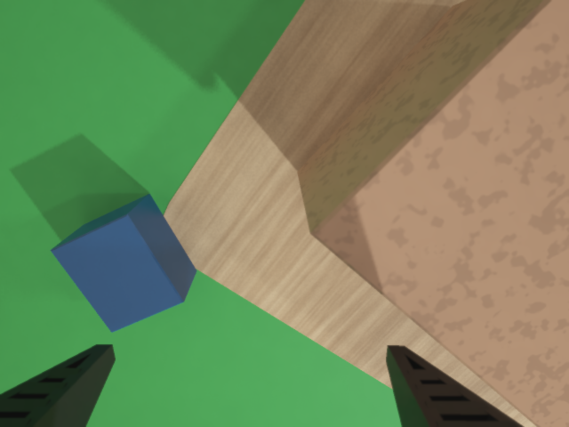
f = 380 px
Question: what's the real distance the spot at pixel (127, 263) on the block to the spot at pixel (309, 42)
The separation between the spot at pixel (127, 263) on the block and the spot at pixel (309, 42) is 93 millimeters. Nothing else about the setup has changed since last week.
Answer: 93 millimeters

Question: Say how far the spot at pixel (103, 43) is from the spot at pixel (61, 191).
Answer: 55 millimeters

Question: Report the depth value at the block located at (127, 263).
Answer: 124 millimeters

